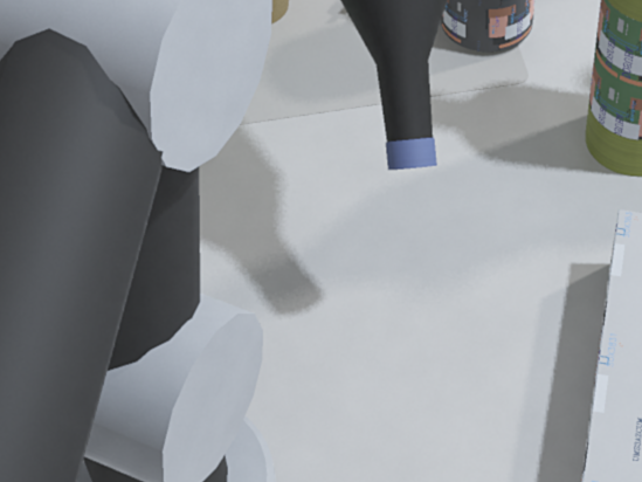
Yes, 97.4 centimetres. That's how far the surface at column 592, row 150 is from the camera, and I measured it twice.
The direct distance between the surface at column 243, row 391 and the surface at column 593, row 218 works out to 33.9 centimetres.
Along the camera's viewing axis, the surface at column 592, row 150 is 97.4 centimetres out.
